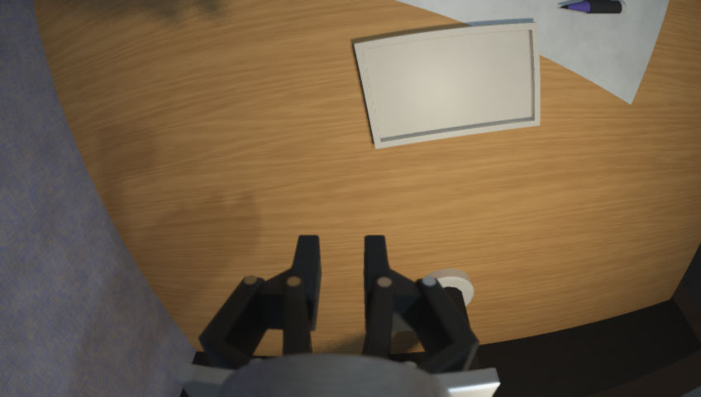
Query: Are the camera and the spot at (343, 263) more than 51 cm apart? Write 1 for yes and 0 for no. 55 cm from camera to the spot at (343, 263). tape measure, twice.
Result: 1
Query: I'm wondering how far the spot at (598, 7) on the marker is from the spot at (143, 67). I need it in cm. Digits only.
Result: 58.9
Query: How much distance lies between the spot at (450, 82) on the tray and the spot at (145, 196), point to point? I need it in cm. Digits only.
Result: 49
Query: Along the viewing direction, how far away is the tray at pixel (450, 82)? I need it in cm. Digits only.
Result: 38.3
